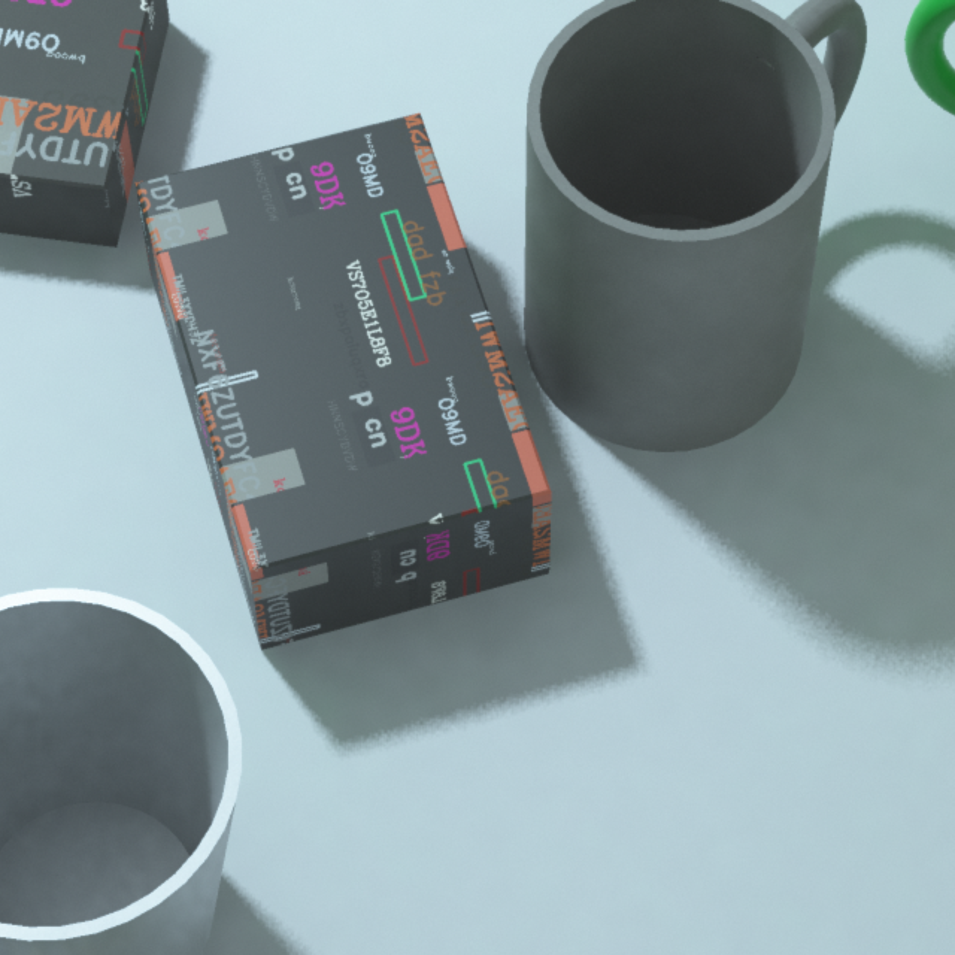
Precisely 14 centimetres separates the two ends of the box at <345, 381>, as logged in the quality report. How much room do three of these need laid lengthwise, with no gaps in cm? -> 42
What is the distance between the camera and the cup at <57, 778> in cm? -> 96.6
